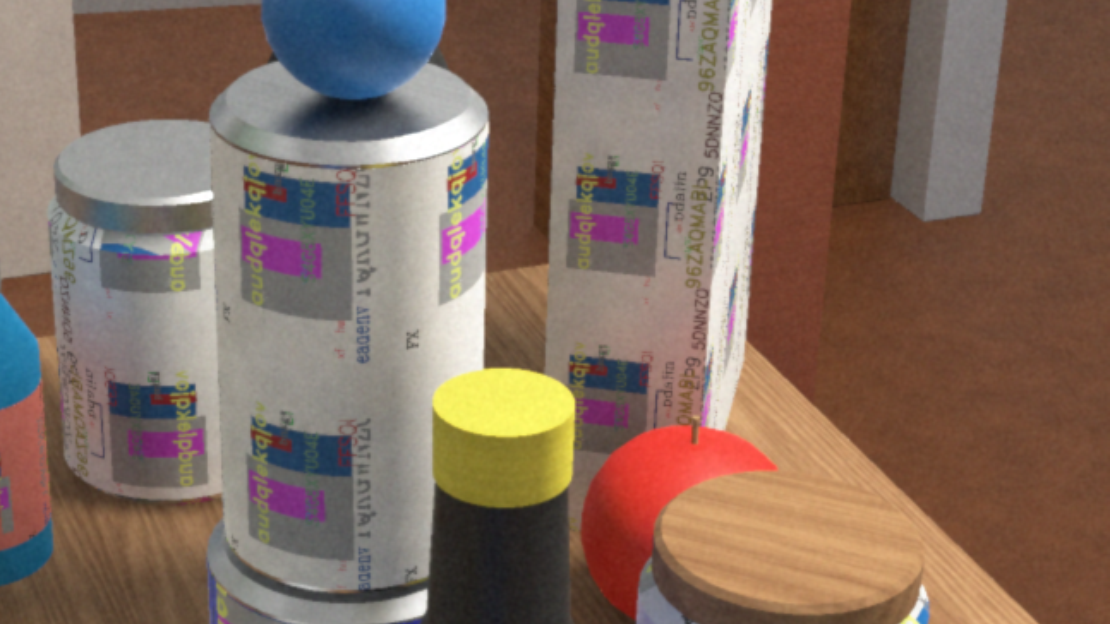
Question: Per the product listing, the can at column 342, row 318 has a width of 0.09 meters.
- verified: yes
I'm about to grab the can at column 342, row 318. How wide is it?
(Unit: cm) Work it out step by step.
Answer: True size = 9.0 cm (given)
Answer: 9.0 cm
